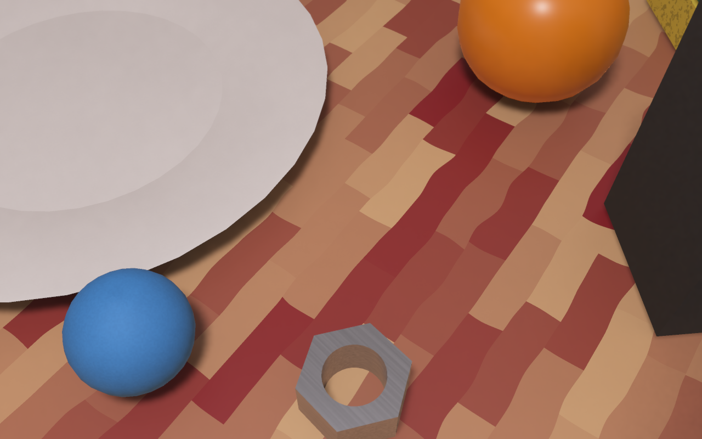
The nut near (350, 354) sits 9 in from the camera.
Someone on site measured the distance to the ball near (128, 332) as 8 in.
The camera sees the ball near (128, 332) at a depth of 8 in.
